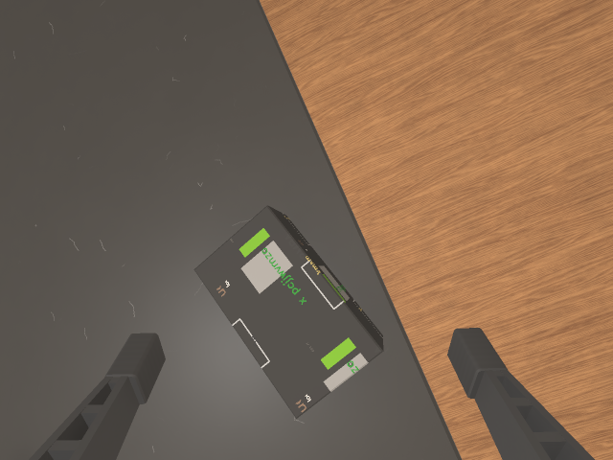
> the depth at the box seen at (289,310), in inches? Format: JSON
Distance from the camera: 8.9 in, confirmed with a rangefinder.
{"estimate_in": 8.9}
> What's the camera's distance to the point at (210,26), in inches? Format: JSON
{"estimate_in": 12.8}
